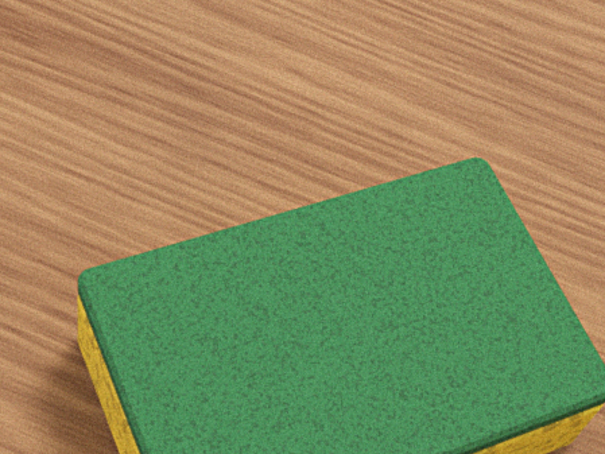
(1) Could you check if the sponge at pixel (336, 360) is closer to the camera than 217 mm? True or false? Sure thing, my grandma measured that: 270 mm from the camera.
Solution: false
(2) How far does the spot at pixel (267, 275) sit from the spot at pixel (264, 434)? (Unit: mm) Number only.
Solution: 36
